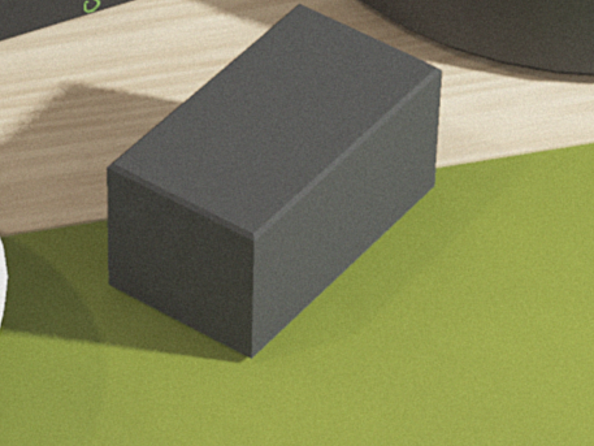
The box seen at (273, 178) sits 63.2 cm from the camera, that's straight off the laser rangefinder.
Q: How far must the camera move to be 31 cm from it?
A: 32.2 cm
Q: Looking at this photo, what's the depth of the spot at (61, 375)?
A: 63.8 cm
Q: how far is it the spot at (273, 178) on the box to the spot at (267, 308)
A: 2.4 cm
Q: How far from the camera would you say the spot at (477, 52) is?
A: 70.3 cm
